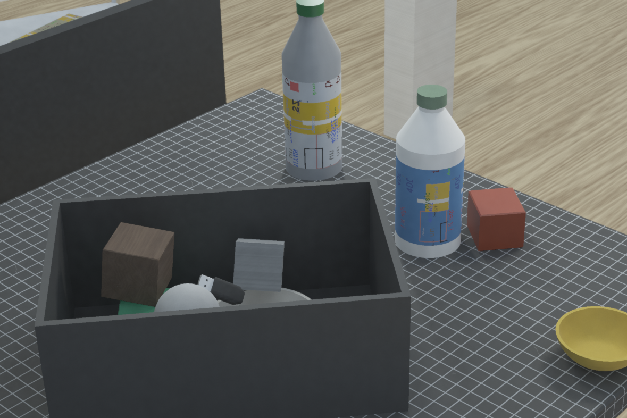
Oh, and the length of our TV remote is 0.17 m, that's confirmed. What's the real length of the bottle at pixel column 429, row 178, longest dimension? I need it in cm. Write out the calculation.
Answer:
Distance from the camera ≈ 127.2 cm
Opposite edges: (427, 257), (432, 85)
Apparent span = sqrt((432 - 427)^2 + (257 - 85)^2) = 172 px
Focal length ≈ 1260 px
Actual span = distance from the camera * apparent span / focal length = 127.2 * 172 / 1260 = 17.4 cm
